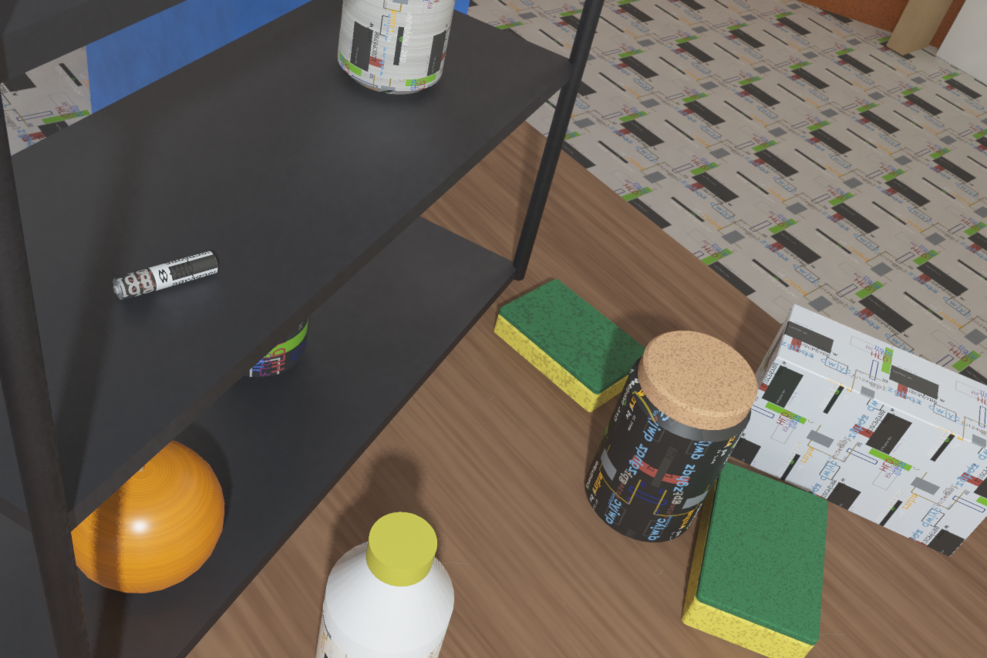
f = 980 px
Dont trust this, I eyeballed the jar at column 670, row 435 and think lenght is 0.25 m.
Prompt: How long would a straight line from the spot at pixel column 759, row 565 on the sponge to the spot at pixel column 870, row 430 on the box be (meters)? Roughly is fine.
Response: 0.12 m.

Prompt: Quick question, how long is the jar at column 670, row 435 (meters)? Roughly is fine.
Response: 0.14 m.

